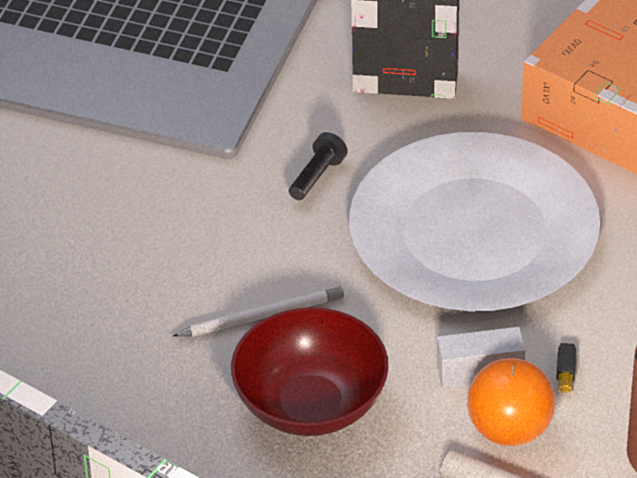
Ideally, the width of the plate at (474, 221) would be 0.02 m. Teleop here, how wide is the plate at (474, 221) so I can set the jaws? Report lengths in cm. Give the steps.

Distance from the camera ~ 247.7 cm
Edges: (349, 221), (599, 221)
Size in the image = 599 - 349 = 250 px
Focal length ~ 2880 px
True size = distance from the camera * size in the image / focal length = 247.7 * 250 / 2880 = 21.5 cm
